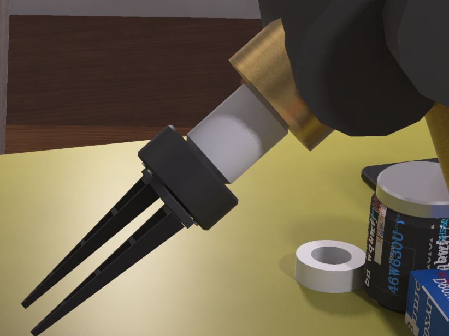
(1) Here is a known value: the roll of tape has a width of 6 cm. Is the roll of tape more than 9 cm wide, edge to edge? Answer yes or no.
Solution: no
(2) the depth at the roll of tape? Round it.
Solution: The camera is 259 cm from the roll of tape.
